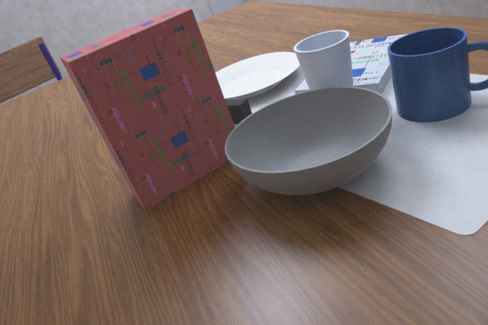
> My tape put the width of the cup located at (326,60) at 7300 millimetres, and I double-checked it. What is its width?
That 7300 millimetres doesn't fit this picture. I'd estimate 66 millimetres.
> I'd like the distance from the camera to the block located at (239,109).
approx. 686 millimetres
